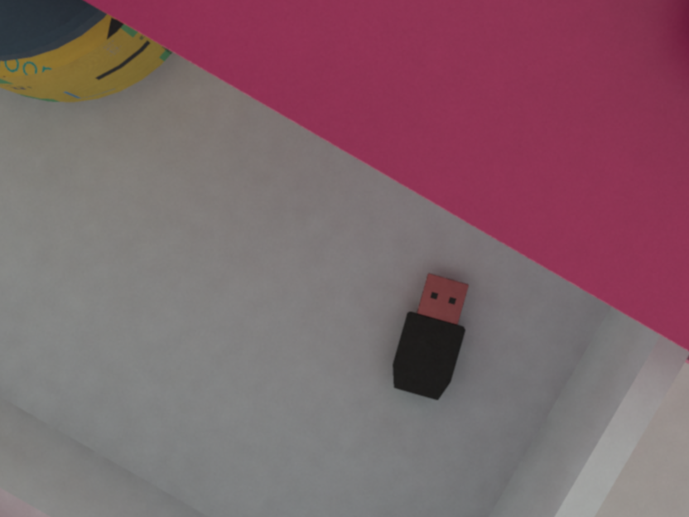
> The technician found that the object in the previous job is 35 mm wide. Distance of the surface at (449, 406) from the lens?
544 mm
